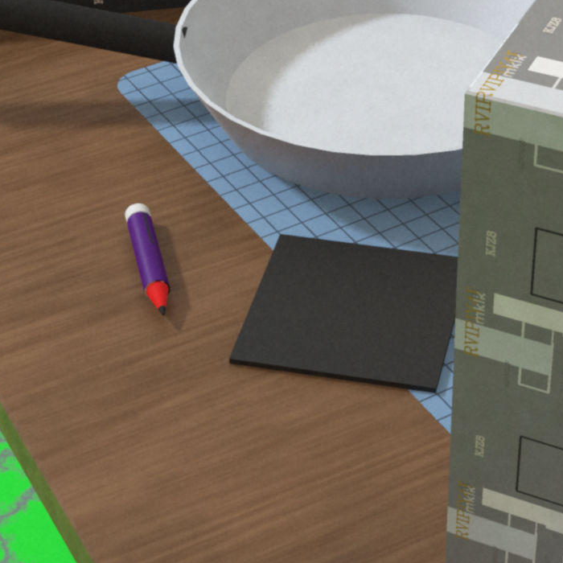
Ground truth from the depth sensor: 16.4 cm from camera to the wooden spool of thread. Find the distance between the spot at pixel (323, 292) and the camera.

87.1 cm

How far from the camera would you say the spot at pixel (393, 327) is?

84.8 cm

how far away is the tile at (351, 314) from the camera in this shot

85.7 cm

